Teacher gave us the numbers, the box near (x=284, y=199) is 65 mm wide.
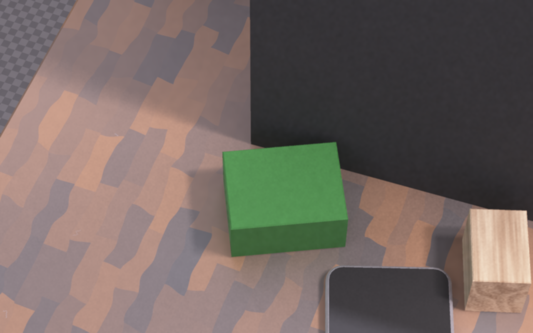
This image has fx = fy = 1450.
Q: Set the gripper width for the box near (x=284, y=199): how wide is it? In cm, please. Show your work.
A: Physical size ≈ 6.5 cm (your figure)
There's nothing to calculate: the width is 6.5 cm.
